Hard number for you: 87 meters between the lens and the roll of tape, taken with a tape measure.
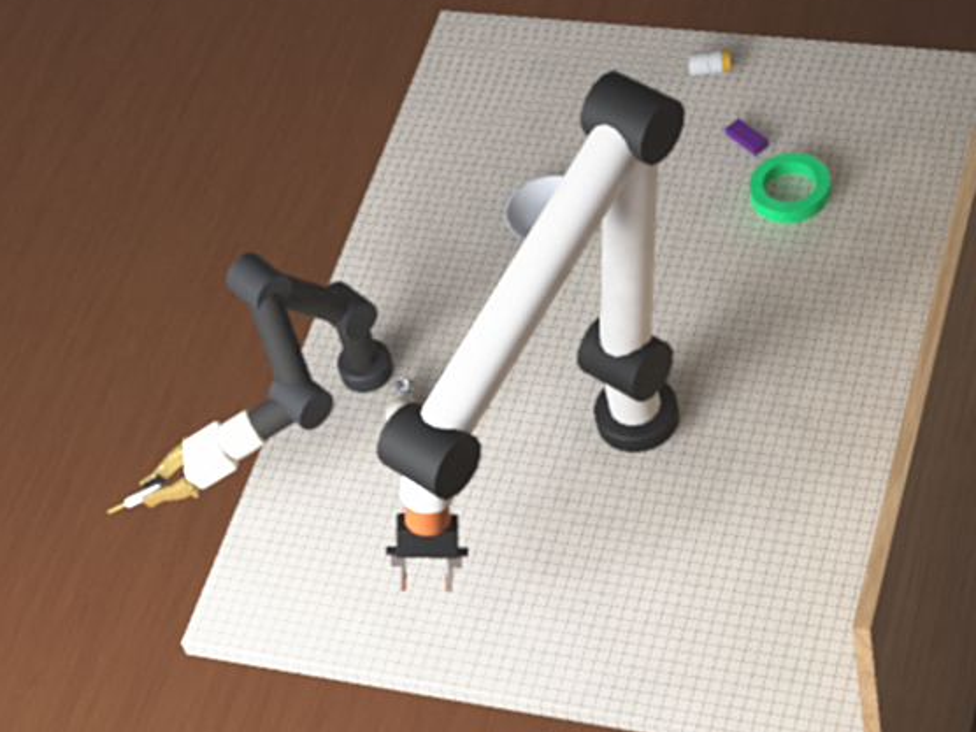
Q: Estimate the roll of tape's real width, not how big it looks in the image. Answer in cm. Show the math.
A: 87 meters can't be right, so I'll go by the picture.
Depth ≈ 361.4 cm
Edges: (750, 187), (829, 187)
Apparent size = 829 - 750 = 79 px
Focal length ≈ 2570 px
Real size = depth × apparent size / focal length = 361.4 × 79 / 2570 = 11.1 cm
